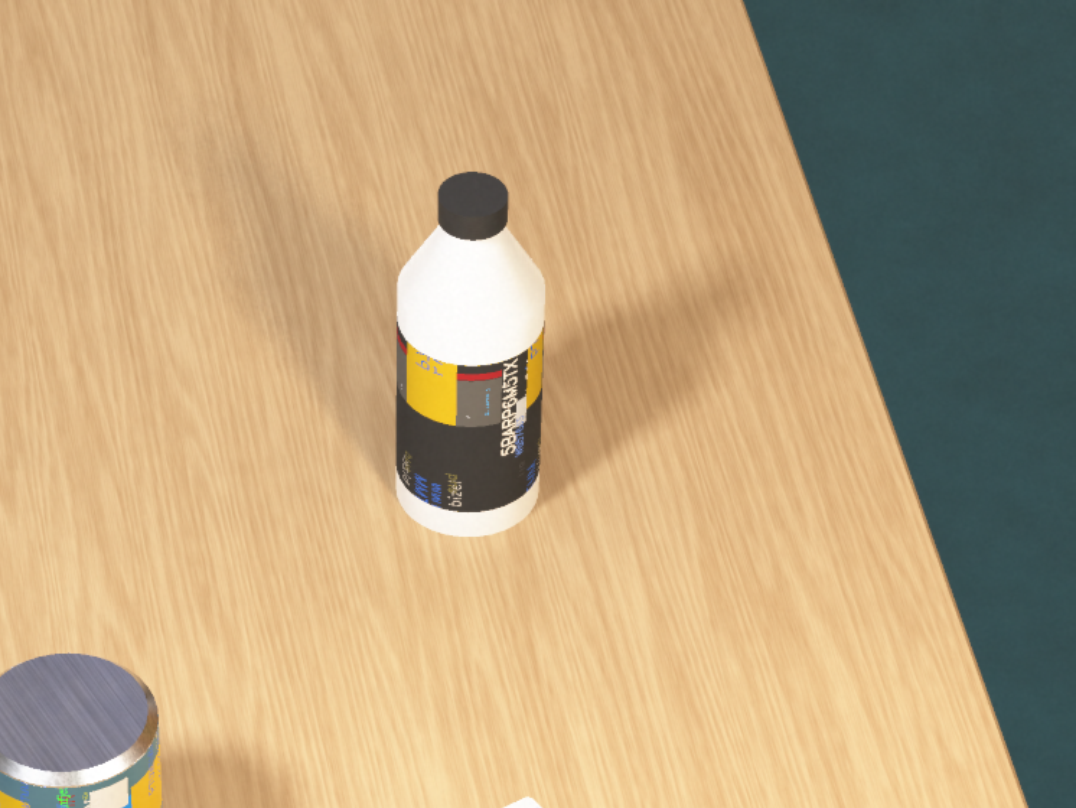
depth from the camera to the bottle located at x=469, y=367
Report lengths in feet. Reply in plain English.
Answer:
Measured from the camera, the bottle located at x=469, y=367 is 7.3 feet away.
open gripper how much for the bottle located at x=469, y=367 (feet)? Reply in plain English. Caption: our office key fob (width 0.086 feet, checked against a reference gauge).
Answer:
The width across the bottle located at x=469, y=367 works out to 0.2 feet.
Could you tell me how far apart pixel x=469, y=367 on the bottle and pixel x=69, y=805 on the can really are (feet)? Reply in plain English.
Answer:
The distance from pixel x=469, y=367 on the bottle to pixel x=69, y=805 on the can is 1 foot.
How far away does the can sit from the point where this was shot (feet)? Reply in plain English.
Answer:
The can sits 6.7 feet from the camera.
